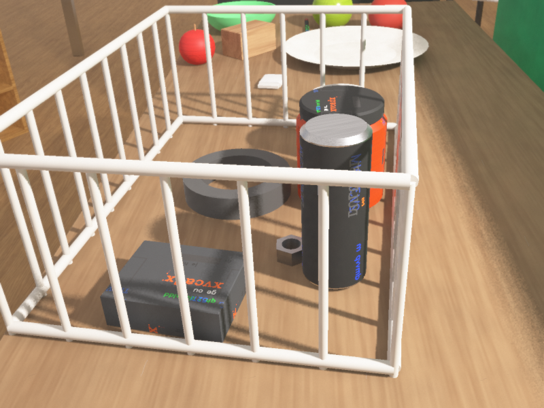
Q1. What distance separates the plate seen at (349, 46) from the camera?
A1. around 1052 millimetres

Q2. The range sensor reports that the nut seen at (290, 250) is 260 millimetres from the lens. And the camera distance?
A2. 260 millimetres

